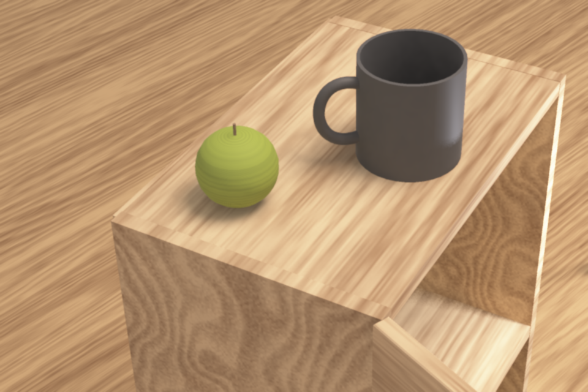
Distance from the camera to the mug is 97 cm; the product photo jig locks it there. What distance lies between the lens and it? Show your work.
Distance ≈ 97.0 cm (your figure)
No estimate is needed, so the answer is 97.0 cm.
